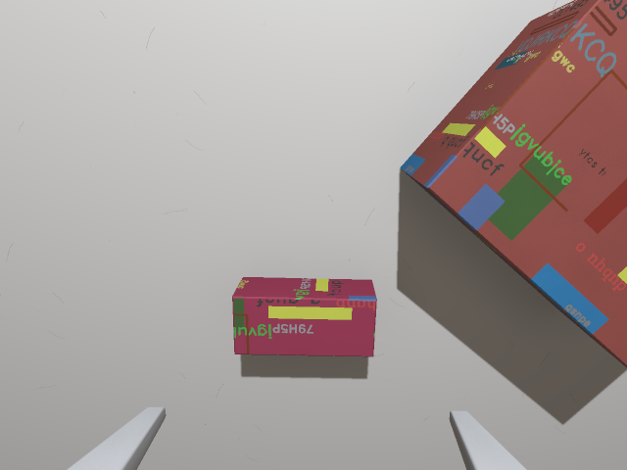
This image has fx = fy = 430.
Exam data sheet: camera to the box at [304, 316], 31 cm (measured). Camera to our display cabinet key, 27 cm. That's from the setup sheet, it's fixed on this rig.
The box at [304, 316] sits 31 cm from the camera.
